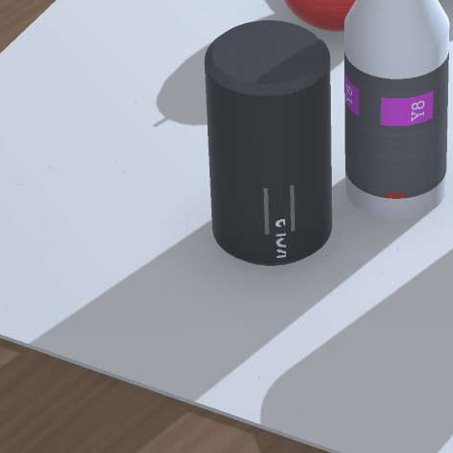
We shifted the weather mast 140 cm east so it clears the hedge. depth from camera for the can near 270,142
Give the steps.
Physical span ≈ 6.4 cm
Edges: (208, 143), (330, 142)
Span in pixels = √((330 - 208)² + (143 - 142)²) = 122 px
Focal length ≈ 2610 px
Depth = focal length · physical span / span in pixels = 2610 · 6.4 / 122 = 136.9 cm
